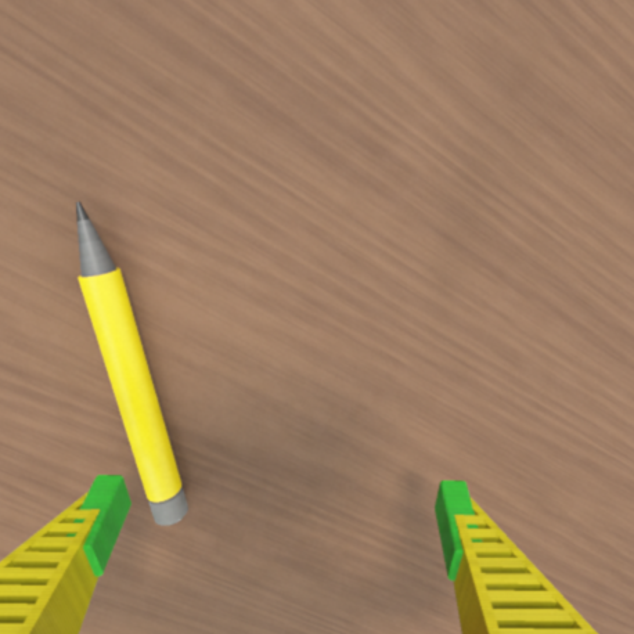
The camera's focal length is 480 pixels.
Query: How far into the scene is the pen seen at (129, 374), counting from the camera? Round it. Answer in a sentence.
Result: The pen seen at (129, 374) is at a depth of 12 cm.
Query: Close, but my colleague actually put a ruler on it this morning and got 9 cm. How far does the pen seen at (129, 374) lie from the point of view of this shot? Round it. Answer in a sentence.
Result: The pen seen at (129, 374) sits 9 cm from the camera.
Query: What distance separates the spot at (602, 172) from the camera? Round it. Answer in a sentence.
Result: The camera is separated from the spot at (602, 172) by 9 cm.
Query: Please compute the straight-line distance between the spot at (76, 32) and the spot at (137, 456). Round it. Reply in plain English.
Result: Straight-line distance, the spot at (76, 32) to the spot at (137, 456): 7 cm.
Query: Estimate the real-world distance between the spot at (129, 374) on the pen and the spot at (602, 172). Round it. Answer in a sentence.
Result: Measured point to point, the spot at (129, 374) on the pen and the spot at (602, 172) are 10 cm apart.
